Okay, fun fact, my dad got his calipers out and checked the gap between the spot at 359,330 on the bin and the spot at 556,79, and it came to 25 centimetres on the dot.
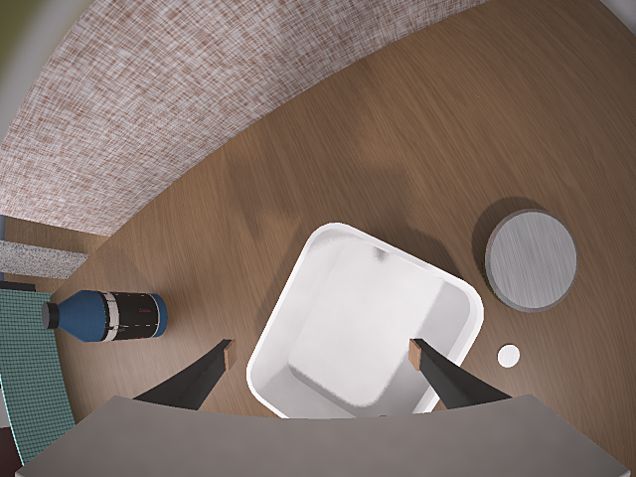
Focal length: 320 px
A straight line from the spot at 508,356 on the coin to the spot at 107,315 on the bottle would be 30.9 centimetres long.
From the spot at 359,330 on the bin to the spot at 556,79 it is 25 centimetres.
